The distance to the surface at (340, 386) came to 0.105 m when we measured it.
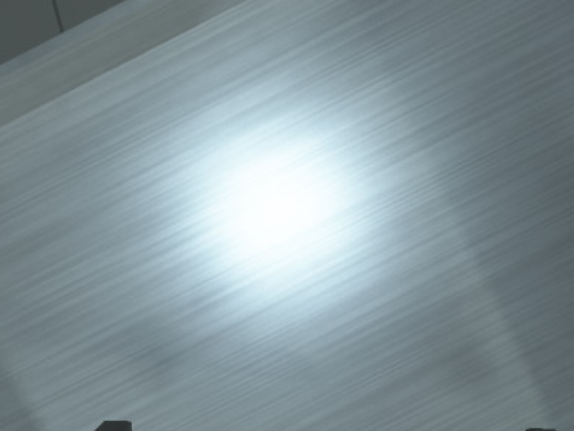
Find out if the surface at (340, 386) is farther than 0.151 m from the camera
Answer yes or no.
no
